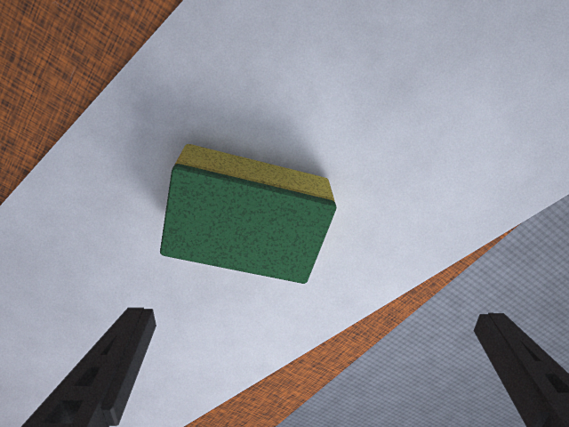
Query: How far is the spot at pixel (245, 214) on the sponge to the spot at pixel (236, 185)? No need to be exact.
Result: 2 cm.
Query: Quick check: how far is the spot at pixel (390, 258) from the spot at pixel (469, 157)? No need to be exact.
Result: 9 cm.
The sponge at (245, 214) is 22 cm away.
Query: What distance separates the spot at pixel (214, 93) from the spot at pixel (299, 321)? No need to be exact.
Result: 19 cm.
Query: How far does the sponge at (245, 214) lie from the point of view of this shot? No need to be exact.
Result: 22 cm.
